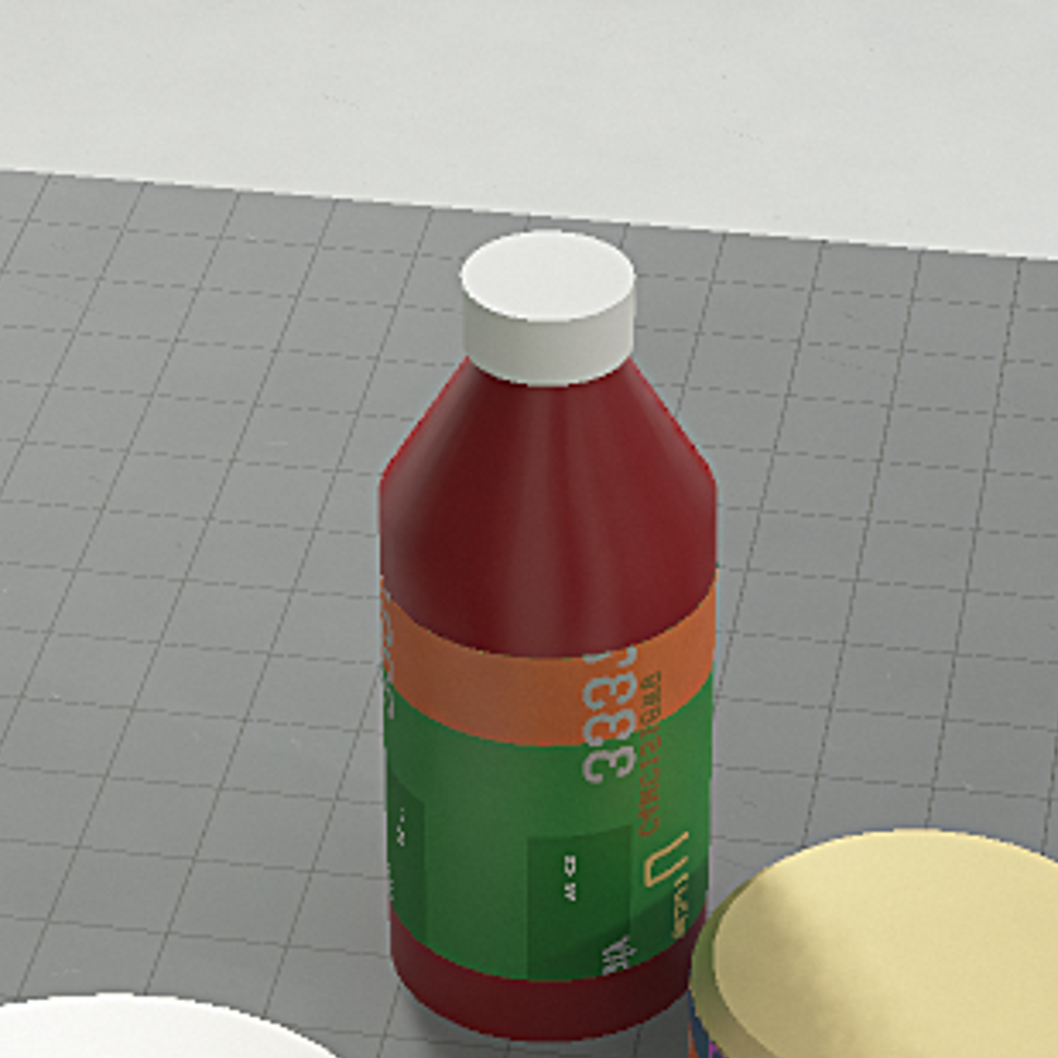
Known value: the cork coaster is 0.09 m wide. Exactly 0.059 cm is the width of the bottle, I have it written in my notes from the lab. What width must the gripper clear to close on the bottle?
That 0.059 cm doesn't fit this picture. I'd estimate 0.059 m.
